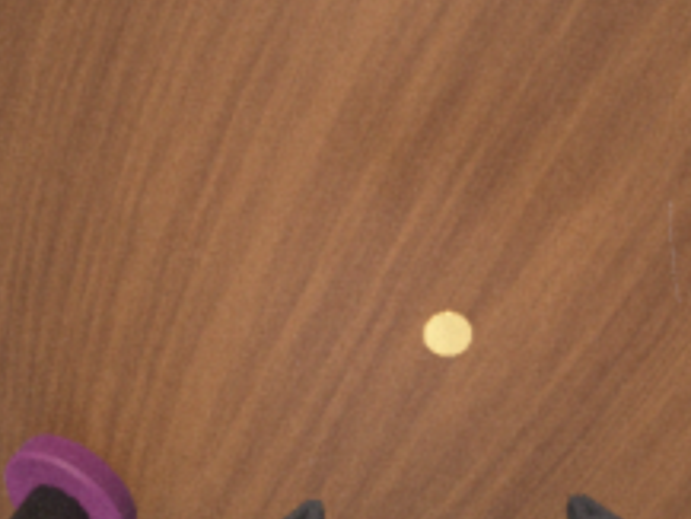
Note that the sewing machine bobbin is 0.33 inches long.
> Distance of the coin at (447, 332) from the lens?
9.5 inches.
